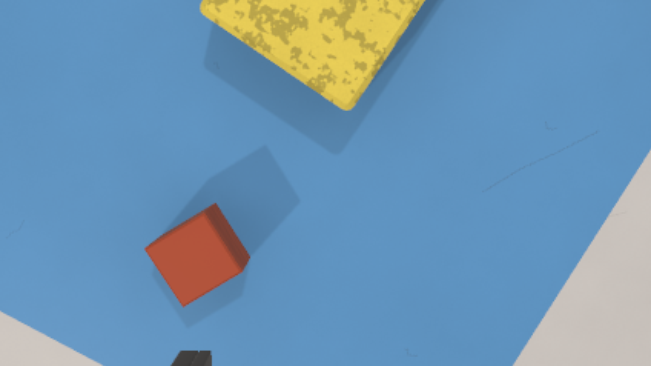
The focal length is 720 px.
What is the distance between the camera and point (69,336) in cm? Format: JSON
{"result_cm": 26.5}
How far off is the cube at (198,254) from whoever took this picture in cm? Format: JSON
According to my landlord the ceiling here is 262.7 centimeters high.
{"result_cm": 23.6}
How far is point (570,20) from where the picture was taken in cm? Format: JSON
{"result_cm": 24.7}
